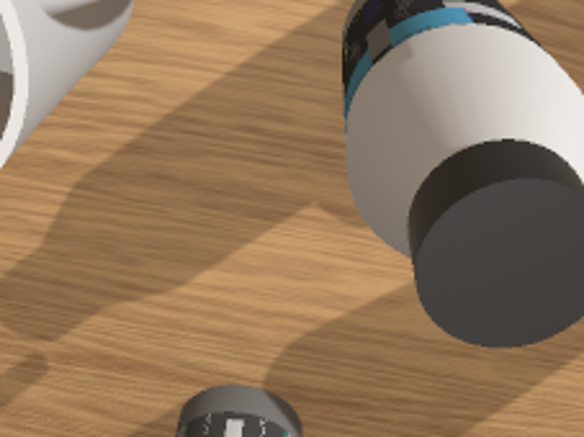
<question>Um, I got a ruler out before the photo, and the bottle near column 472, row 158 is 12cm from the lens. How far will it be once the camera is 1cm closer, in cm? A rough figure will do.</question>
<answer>11cm</answer>
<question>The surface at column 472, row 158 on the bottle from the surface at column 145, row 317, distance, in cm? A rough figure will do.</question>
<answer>22cm</answer>
